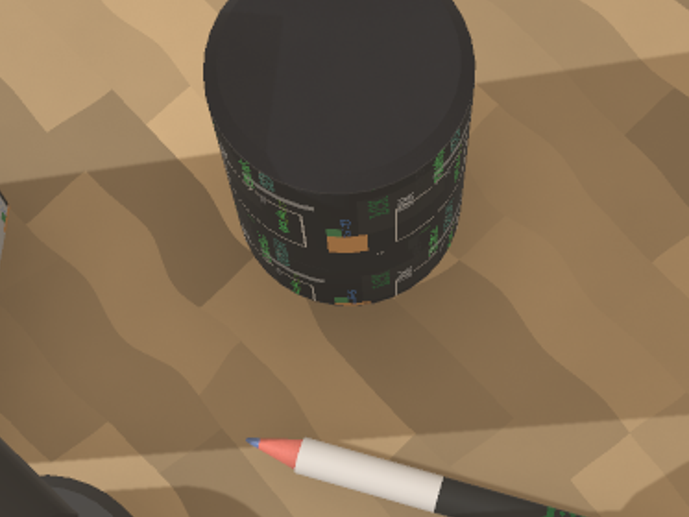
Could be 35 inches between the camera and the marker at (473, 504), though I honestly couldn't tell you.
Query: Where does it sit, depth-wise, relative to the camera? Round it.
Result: About 19 inches from the camera.
